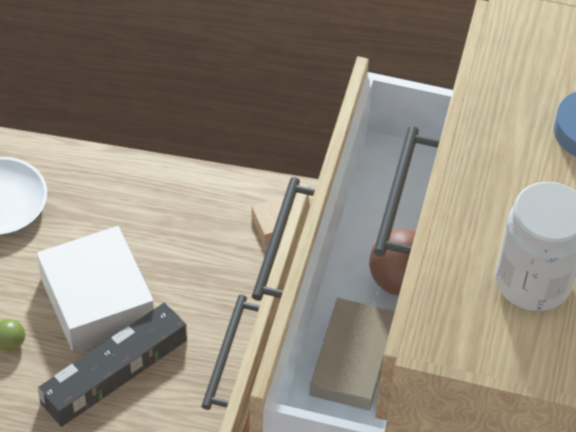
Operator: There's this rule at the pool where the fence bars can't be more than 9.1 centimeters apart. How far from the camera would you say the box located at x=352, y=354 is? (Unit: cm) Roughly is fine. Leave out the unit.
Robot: 157
